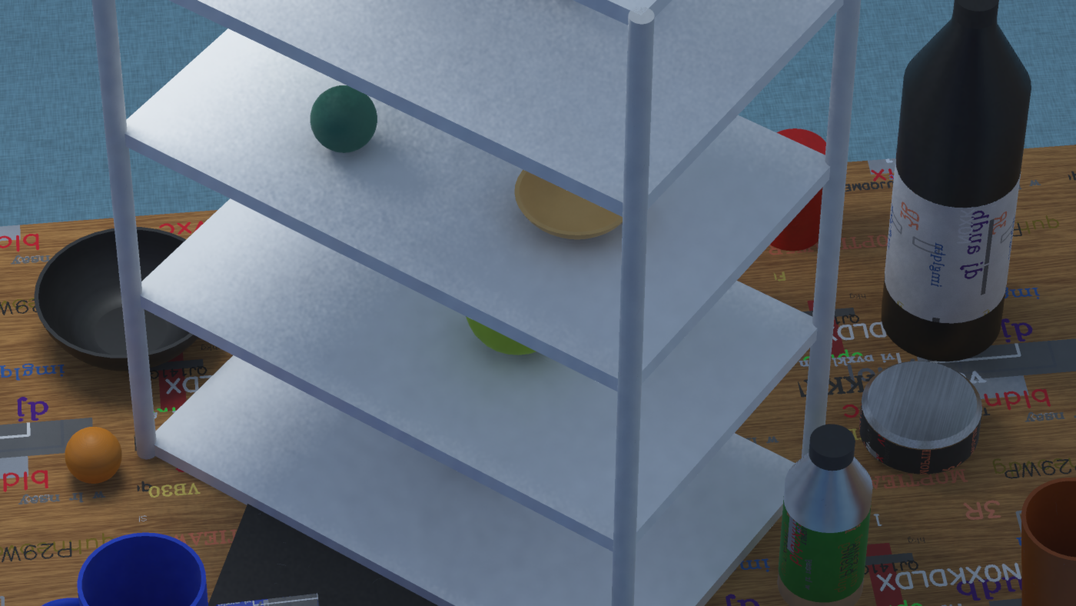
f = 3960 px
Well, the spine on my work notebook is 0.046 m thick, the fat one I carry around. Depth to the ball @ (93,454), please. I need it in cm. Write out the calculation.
Real size ≈ 3.9 cm
Endpoints: (64, 455), (121, 455)
Size in the image = 121 − 64 = 57 px
Distance from the camera = focal length × real size ÷ size in the image = 3960 × 3.9 ÷ 57 = 270.9 cm
